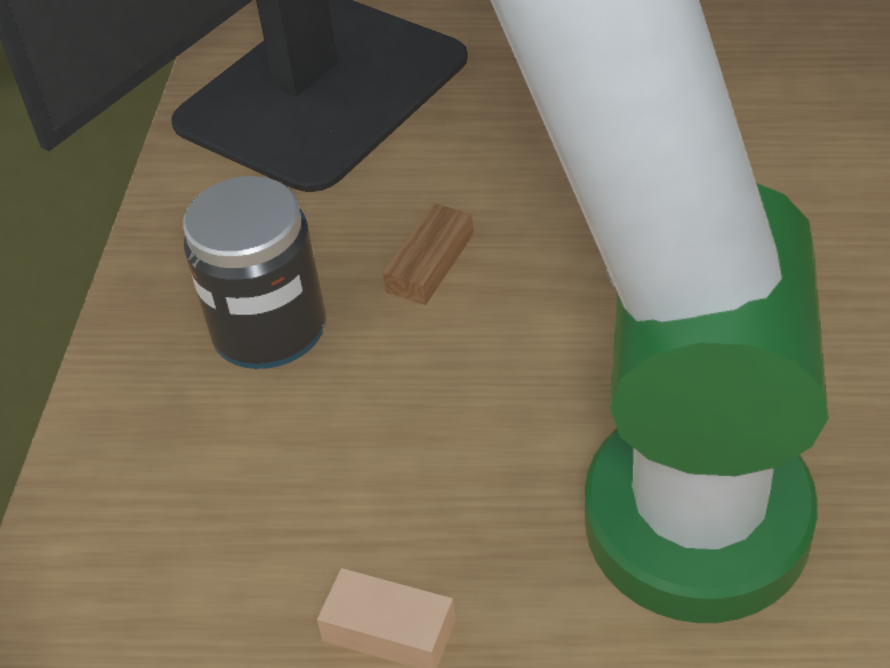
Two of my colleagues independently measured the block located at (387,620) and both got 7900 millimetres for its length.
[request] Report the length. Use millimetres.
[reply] That 7900 millimetres doesn't fit this picture. I'd estimate 73 millimetres.
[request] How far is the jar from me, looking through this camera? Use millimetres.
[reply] 838 millimetres.
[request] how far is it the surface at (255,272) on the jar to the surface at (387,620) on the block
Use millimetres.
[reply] 234 millimetres.
